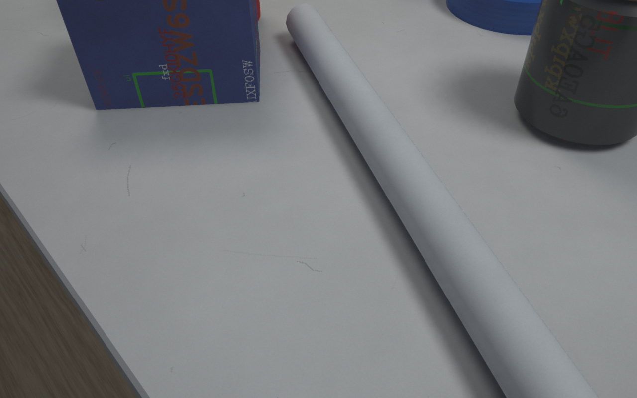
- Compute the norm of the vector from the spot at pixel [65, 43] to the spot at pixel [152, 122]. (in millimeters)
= 133
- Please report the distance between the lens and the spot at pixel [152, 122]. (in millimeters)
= 310
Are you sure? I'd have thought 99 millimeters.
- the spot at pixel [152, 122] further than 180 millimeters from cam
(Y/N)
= Y.
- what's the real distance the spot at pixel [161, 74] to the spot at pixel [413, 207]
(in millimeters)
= 173
